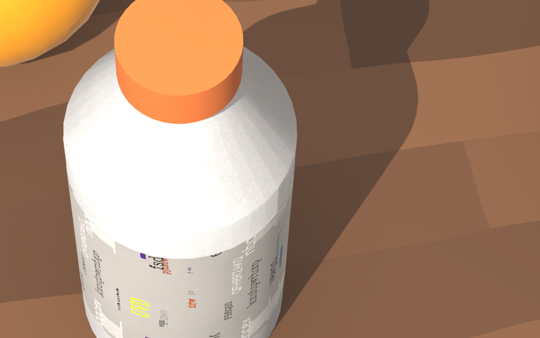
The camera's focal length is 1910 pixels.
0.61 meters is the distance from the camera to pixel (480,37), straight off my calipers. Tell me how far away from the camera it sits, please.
0.61 meters from the camera.
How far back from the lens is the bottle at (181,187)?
The camera is 0.46 meters from the bottle at (181,187).
